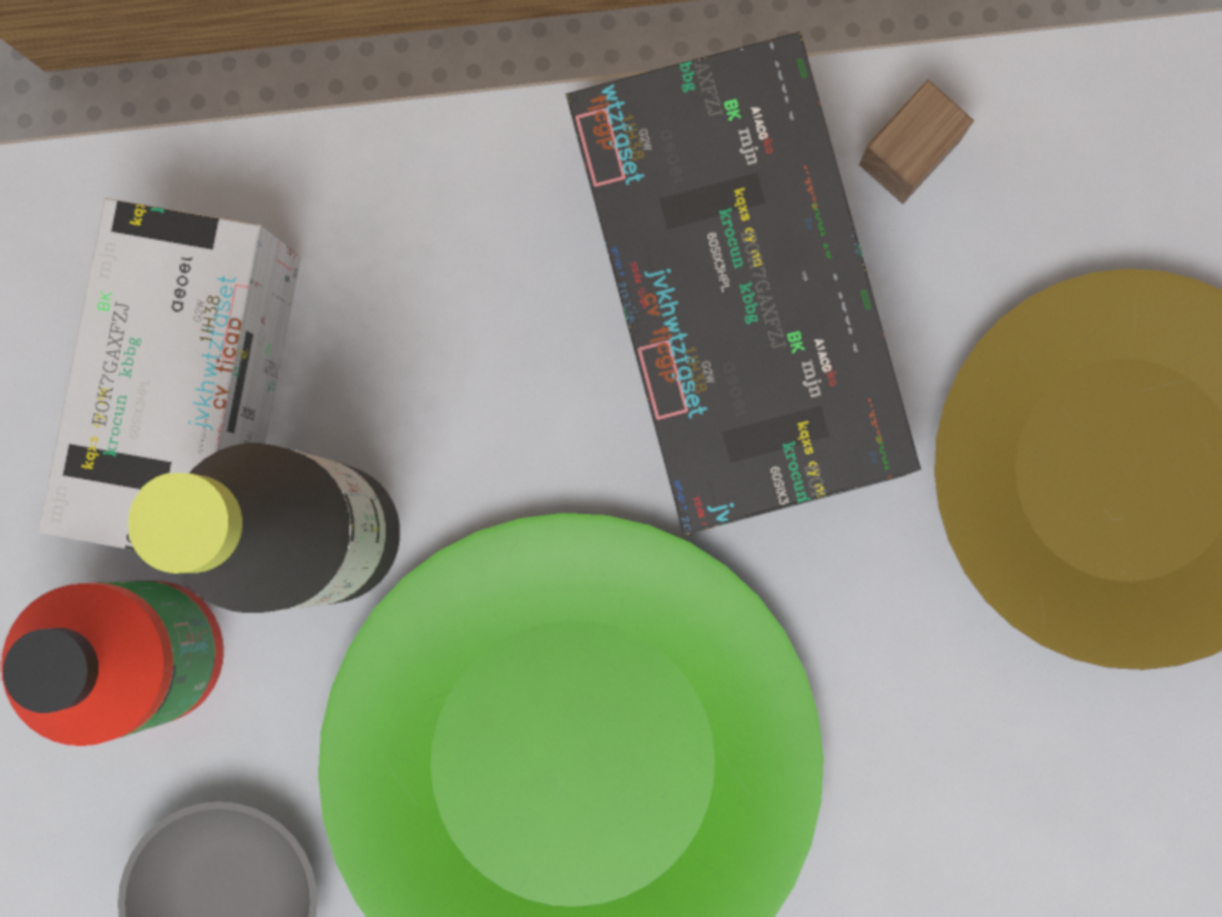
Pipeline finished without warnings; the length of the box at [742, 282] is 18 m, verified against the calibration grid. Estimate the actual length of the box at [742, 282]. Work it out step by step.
18 m can't be right, so I'll go by the picture.
Depth ≈ 70.6 cm
Edge pixels: (684, 62), (802, 503)
Apparent span = √((802 − 684)² + (503 − 62)²) = 457 px
Focal length ≈ 1800 px
Physical span = depth × apparent span / focal length = 70.6 × 457 / 1800 = 17.9 cm
